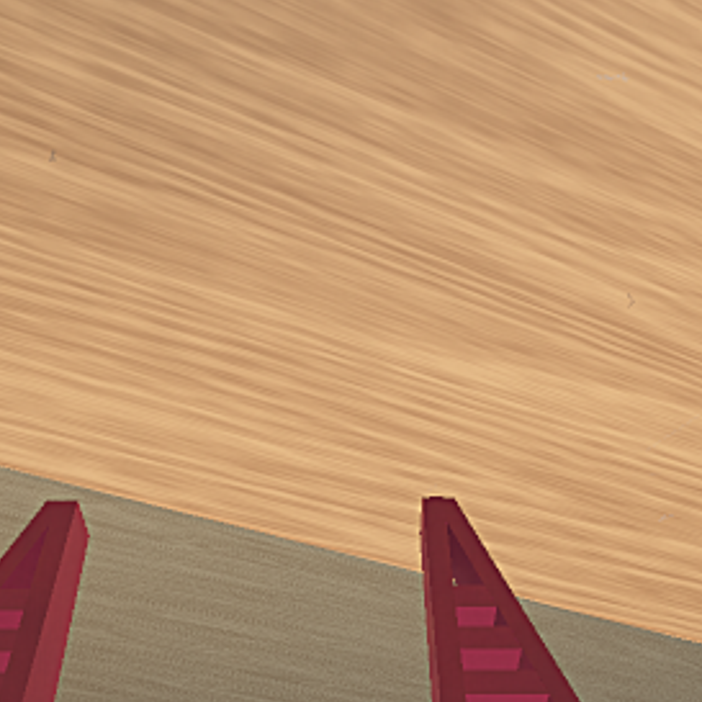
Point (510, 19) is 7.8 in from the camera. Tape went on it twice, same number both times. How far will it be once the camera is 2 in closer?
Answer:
5.8 in.
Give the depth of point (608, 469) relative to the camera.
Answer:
12.2 in.
